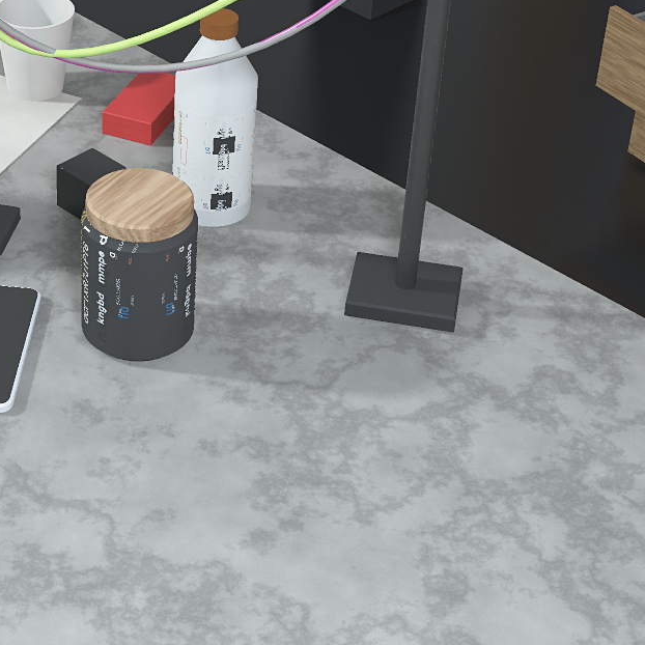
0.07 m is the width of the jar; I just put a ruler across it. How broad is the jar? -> 0.07 m
